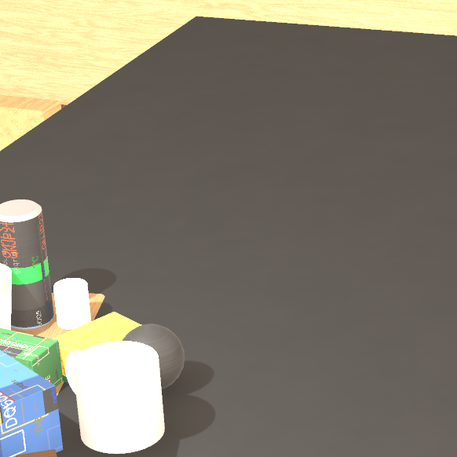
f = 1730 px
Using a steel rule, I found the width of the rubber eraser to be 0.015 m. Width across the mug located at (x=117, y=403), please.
0.08 m

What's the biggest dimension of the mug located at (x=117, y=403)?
0.11 m

